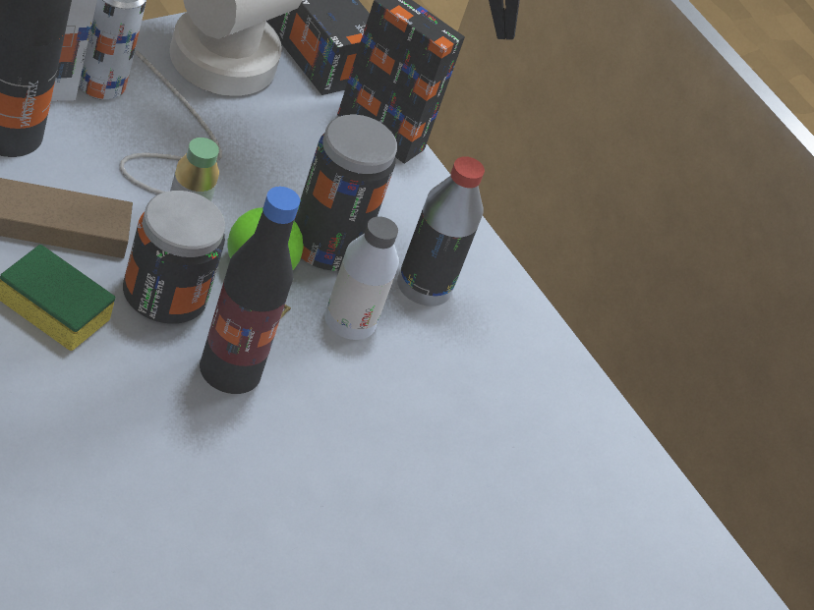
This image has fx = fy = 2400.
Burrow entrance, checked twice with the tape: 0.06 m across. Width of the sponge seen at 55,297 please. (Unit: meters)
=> It measures about 0.07 m.
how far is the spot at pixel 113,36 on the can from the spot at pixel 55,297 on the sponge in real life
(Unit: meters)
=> Straight line: 0.33 m.
